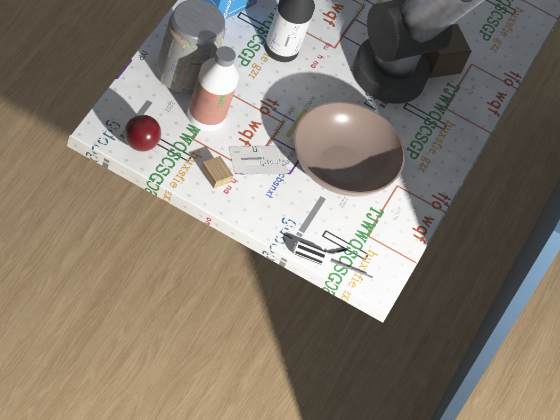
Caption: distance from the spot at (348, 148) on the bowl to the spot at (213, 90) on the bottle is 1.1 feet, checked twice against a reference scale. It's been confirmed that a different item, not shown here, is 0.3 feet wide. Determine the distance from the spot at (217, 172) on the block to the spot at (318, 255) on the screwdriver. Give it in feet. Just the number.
0.9
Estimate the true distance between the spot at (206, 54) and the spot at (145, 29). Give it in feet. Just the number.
4.8
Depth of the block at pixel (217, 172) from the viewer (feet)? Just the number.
12.6
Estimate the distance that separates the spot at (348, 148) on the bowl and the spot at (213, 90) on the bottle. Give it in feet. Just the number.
1.1
